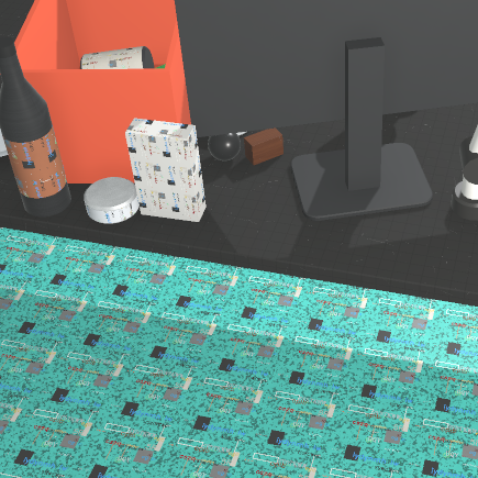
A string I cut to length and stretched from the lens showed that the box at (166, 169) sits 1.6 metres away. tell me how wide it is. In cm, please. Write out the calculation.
Depth = 160.0 cm (as stated)
Edge pixels: (133, 174), (200, 165)
Span in pixels = √((200 − 133)² + (174 − 165)²) = 68 px
Focal length ≈ 930 px
Real span = depth × span in pixels / focal length = 160.0 × 68 / 930 = 11.7 cm
